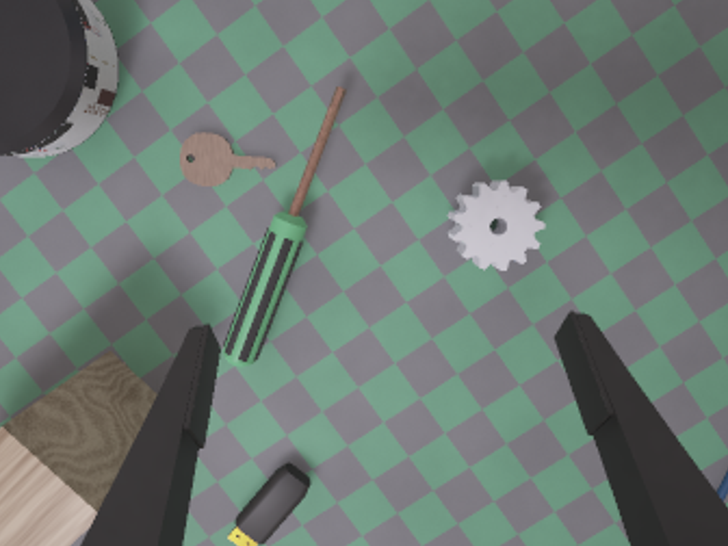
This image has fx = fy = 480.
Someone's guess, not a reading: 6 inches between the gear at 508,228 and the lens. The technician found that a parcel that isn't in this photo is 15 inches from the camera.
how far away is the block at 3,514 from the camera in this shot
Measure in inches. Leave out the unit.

7

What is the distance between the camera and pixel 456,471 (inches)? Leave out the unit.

10

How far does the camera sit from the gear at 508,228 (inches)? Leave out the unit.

9

